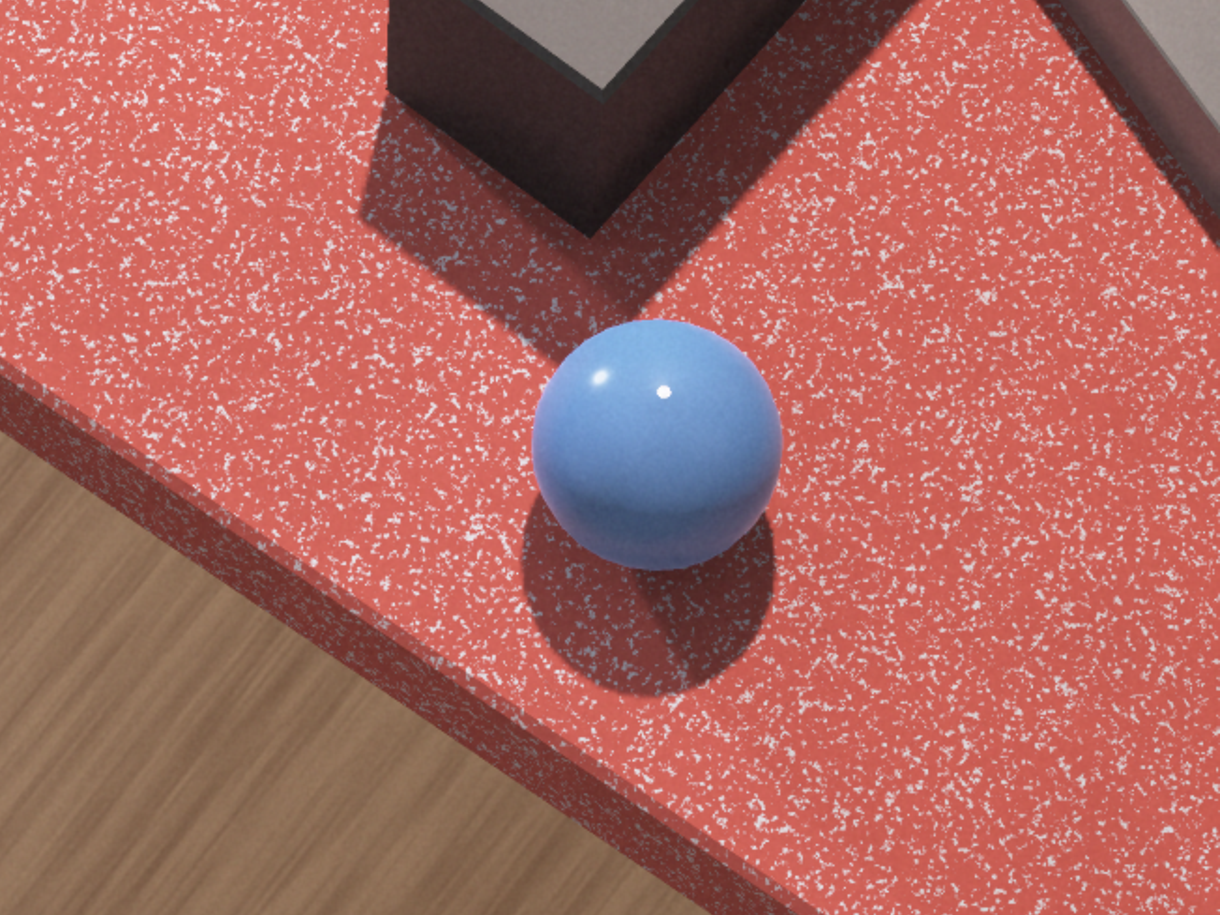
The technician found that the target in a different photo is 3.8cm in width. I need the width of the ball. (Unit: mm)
42 millimeters
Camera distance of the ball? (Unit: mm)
1018 millimeters
